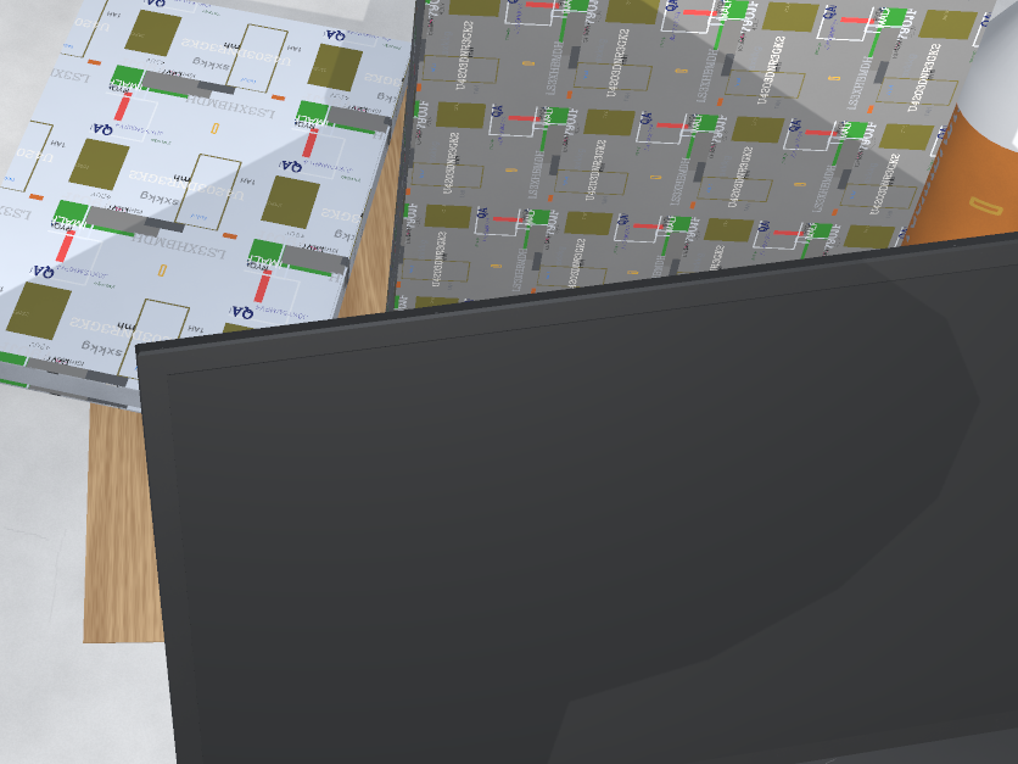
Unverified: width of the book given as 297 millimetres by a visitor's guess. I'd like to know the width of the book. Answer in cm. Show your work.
Distance ≈ 97.0 cm
Endpoints: (13, 158), (353, 260)
Apparent size = sqrt((353 - 13)^2 + (260 - 158)^2) = 355 px
Focal length ≈ 2090 px
Actual size = distance * apparent size / focal length = 97.0 * 355 / 2090 = 16.5 cm
